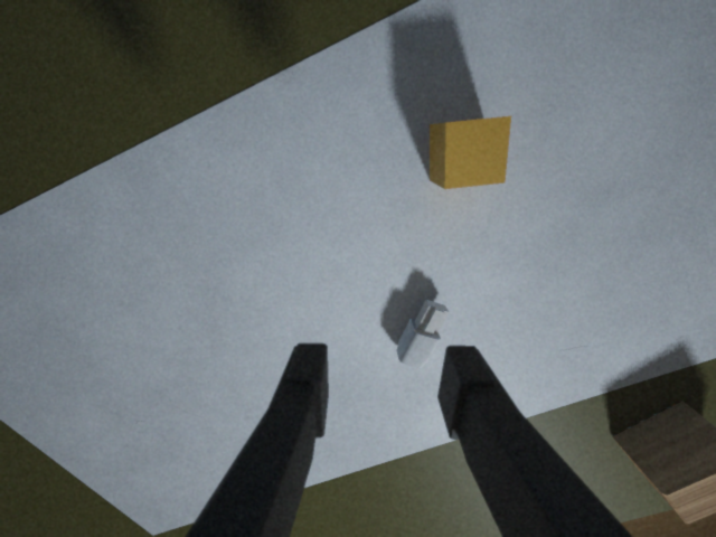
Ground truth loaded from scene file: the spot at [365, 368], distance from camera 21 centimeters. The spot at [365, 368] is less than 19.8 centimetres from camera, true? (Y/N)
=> N
